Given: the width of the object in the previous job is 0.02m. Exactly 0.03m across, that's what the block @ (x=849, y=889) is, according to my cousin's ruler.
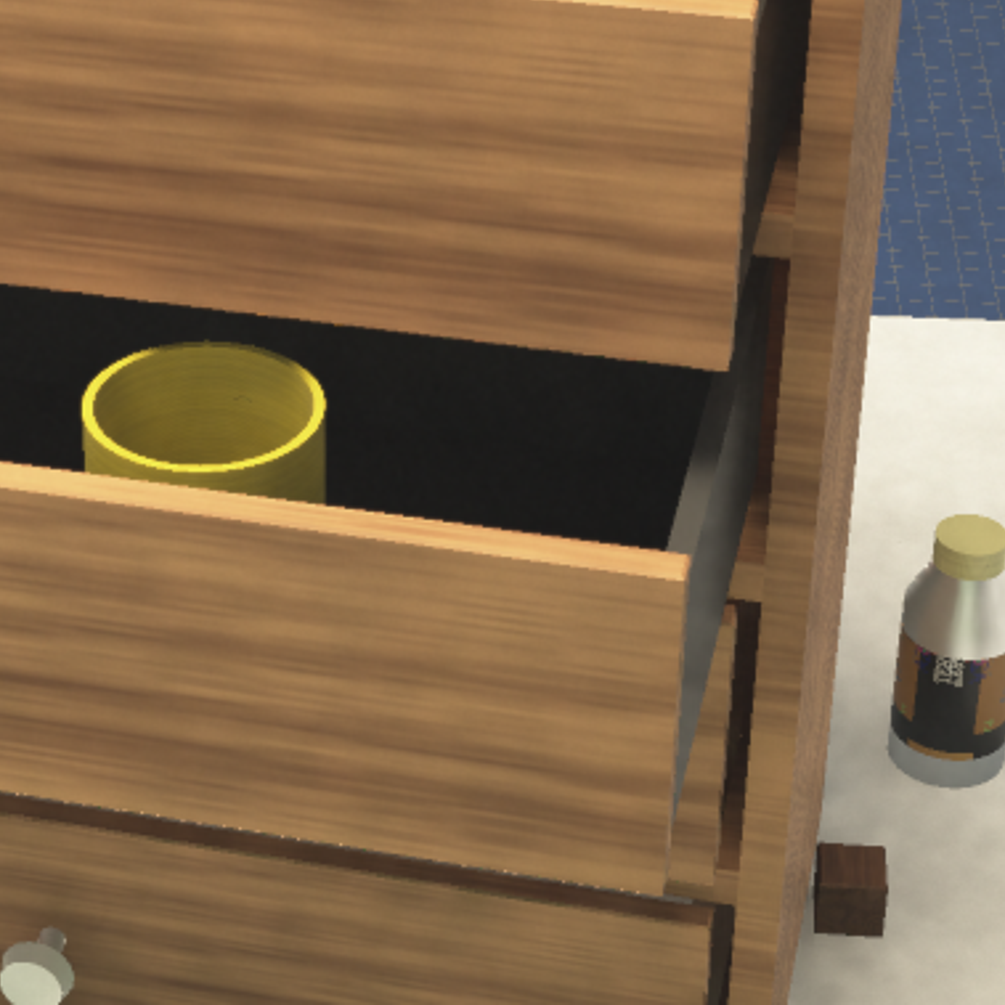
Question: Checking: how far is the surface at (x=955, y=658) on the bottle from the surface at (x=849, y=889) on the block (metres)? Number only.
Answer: 0.13

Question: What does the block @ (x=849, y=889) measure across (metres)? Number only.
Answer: 0.03

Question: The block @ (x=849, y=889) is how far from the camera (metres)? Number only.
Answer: 1.44

